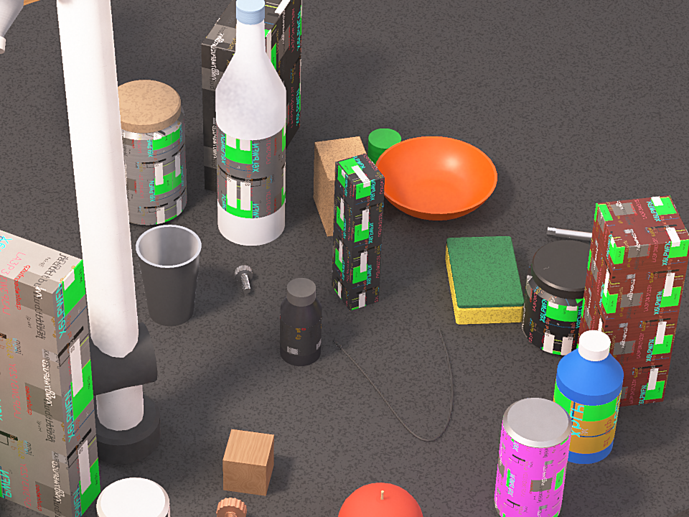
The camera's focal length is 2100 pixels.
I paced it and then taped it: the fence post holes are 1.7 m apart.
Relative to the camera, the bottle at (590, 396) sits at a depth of 2.06 m.
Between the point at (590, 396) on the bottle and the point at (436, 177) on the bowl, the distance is 0.48 m.
